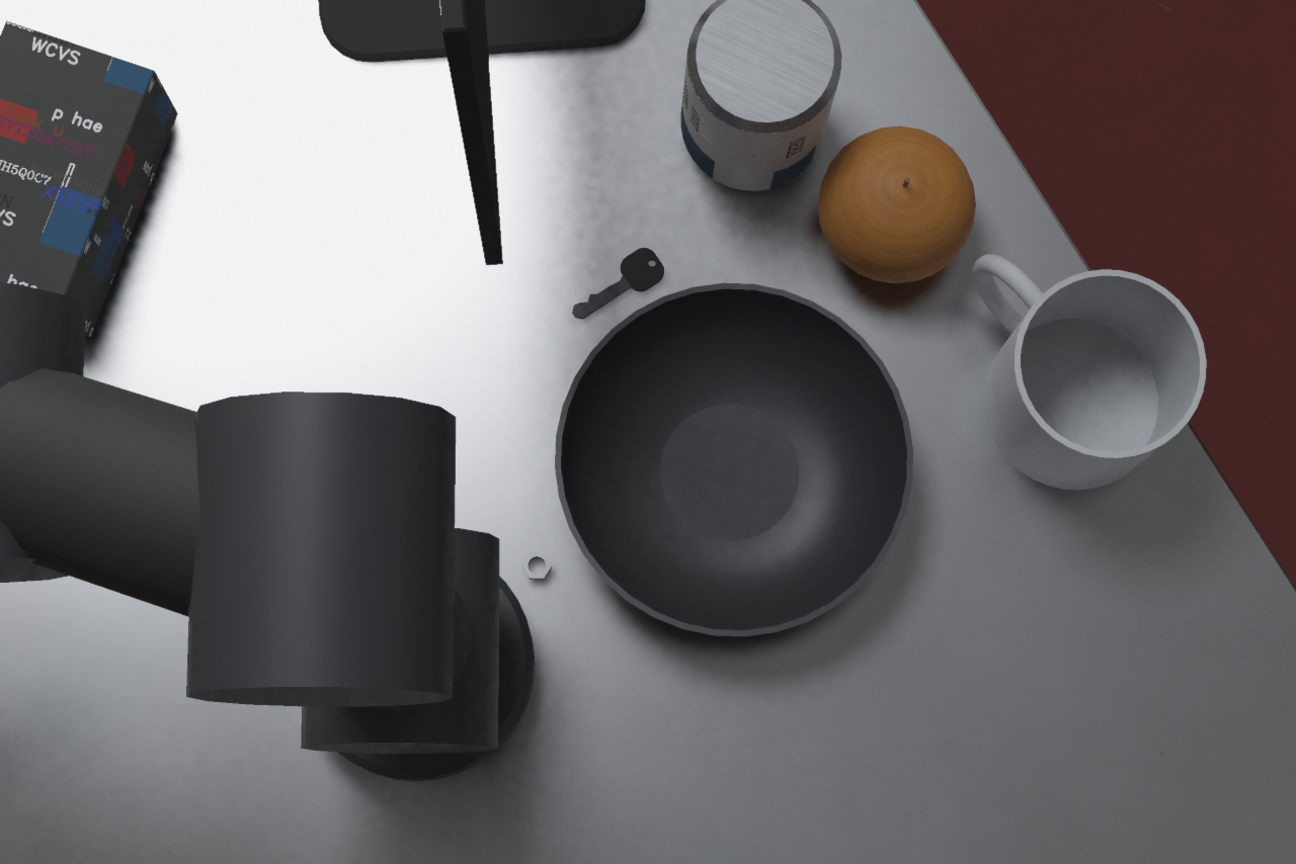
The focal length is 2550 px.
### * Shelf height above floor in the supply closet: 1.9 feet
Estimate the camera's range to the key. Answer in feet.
4.3

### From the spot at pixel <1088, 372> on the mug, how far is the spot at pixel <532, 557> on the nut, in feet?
1

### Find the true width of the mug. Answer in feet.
0.4

